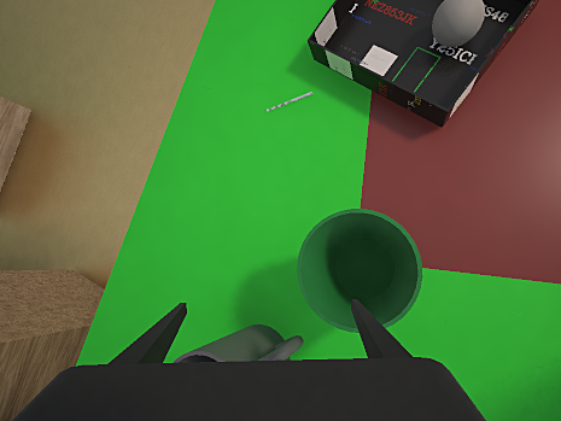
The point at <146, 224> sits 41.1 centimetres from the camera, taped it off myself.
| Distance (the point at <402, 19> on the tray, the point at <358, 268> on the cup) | 27.7 centimetres |
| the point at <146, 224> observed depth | 41.1 centimetres |
